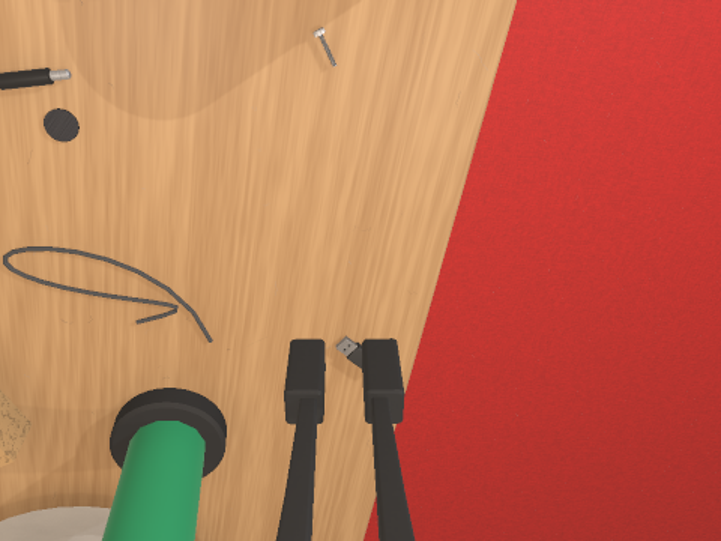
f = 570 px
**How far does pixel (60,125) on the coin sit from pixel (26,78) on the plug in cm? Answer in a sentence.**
I'd say 3.1 centimeters.

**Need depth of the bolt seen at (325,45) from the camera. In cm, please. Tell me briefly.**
33.9 centimeters or so.

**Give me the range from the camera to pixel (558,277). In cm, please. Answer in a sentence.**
Its depth is about 122.4 centimeters.

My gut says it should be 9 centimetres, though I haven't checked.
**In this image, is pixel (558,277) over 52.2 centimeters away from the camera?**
yep

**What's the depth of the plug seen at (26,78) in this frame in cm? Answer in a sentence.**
It's about 31.8 centimeters away.

